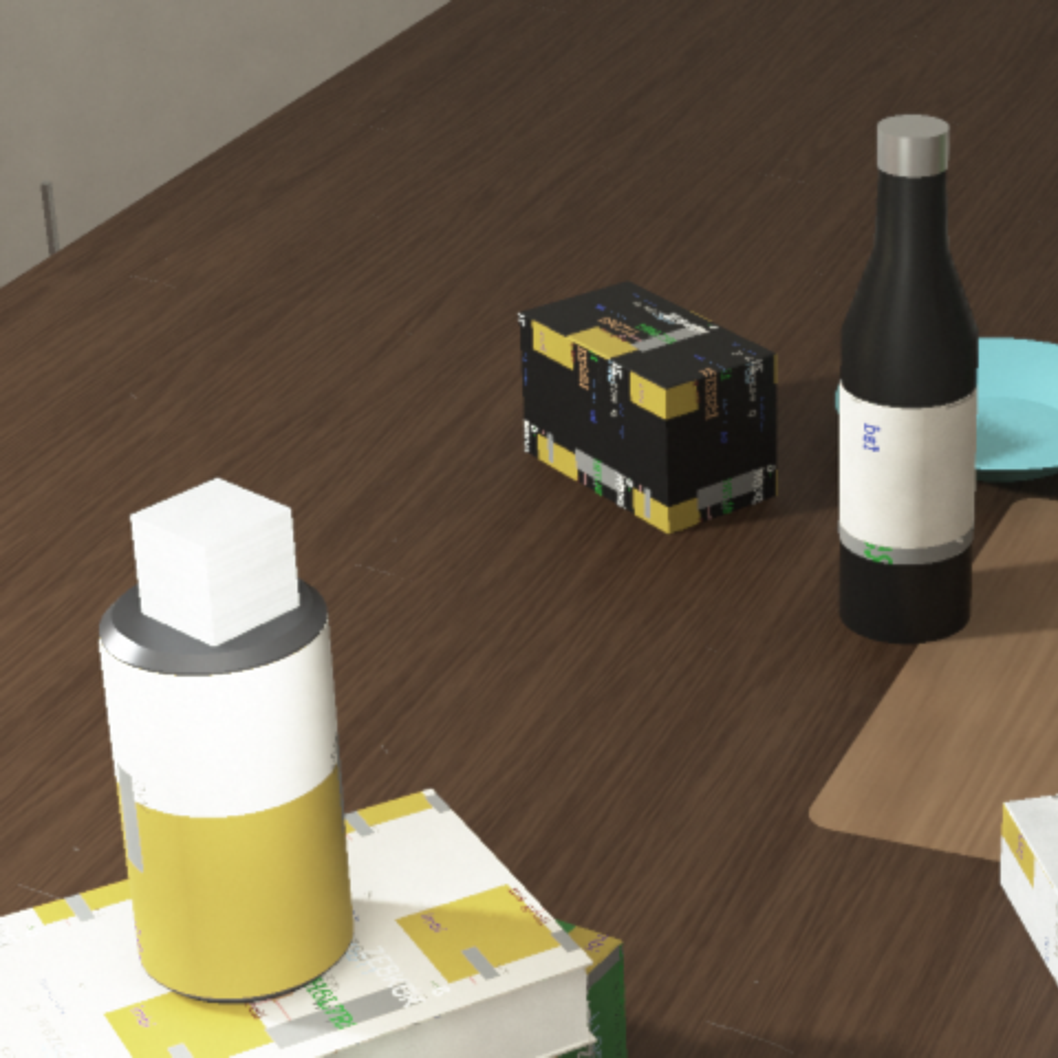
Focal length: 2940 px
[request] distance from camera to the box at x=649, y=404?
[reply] 138 cm.
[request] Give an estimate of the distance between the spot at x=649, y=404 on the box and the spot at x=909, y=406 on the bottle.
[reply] 17.4 cm.
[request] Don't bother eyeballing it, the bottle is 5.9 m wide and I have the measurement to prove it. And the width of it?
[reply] About 5.9 cm, going by the photo. Is 5.9 m a typo?
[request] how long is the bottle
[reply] 23.5 cm.
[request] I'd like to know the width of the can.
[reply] 6.5 cm.
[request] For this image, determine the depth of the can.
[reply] 86.1 cm.
